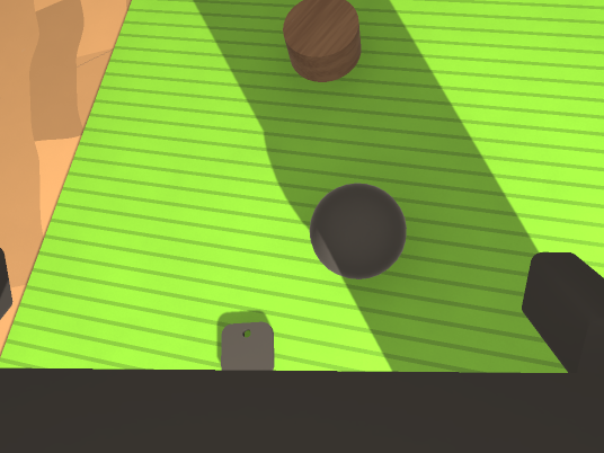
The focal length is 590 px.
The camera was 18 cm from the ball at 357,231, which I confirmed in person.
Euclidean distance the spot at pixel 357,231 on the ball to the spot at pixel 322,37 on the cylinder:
8.6 cm.
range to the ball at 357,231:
18 cm.
